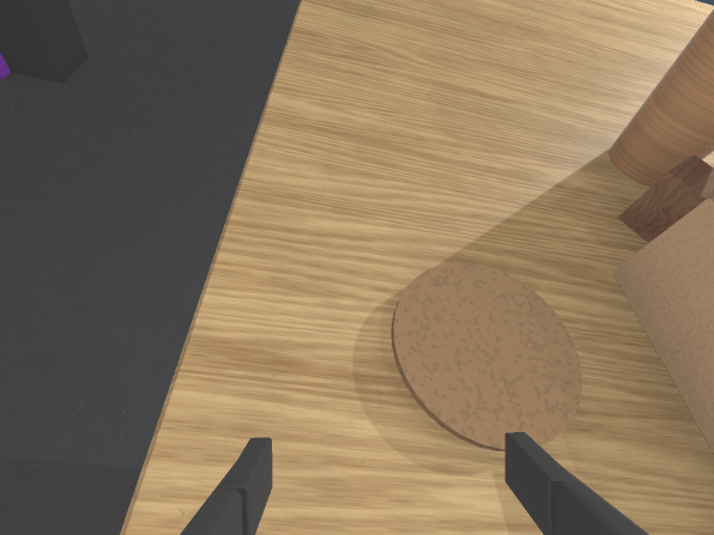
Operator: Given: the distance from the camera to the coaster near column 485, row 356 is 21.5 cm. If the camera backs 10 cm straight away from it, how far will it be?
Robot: 31.5 cm
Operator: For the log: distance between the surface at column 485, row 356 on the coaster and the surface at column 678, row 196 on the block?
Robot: 20.8 cm
